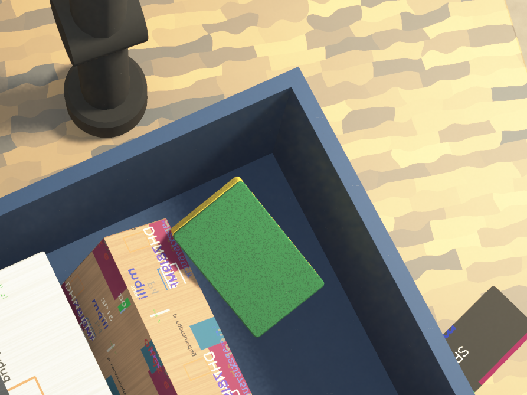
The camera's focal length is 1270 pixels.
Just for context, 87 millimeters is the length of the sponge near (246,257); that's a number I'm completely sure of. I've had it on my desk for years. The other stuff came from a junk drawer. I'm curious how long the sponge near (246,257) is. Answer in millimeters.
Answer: 87 millimeters
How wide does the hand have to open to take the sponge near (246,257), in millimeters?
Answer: 55 millimeters
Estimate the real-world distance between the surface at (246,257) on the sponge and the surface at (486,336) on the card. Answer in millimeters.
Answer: 218 millimeters
